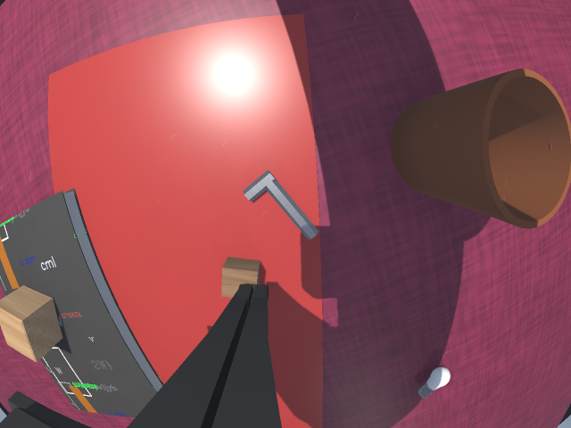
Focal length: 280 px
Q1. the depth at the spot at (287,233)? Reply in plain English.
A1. The distance from the camera to the spot at (287,233) is 174 mm.

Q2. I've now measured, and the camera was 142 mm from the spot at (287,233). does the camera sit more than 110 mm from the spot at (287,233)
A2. Yes

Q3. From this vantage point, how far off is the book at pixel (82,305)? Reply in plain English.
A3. Relative to the camera, the book at pixel (82,305) sits at a depth of 139 mm.

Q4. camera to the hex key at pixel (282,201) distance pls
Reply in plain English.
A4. The depth of the hex key at pixel (282,201) is 132 mm.

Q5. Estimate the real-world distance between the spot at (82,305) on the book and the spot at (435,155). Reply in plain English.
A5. The segment joining the spot at (82,305) on the book and the spot at (435,155) has a length of 208 mm.

